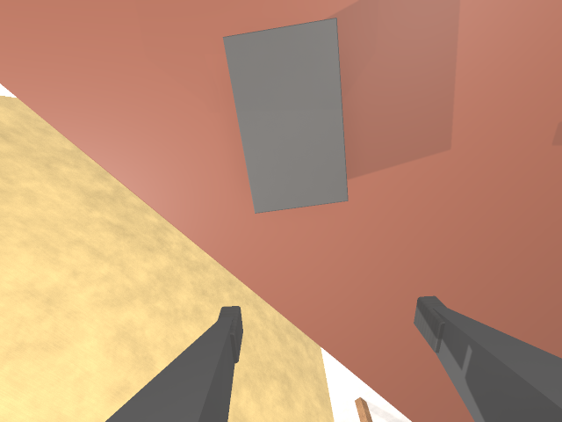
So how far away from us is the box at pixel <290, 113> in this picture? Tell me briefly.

In camera coordinates, the box at pixel <290, 113> has a depth of 18.5 cm.

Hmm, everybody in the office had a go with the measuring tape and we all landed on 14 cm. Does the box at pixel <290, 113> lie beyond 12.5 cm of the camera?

Yes.

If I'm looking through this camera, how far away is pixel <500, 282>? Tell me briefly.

Measured from the camera, pixel <500, 282> is 23.6 cm away.

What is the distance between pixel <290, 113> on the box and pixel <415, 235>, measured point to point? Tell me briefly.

A string stretched from pixel <290, 113> on the box to pixel <415, 235> would measure 16.3 cm.

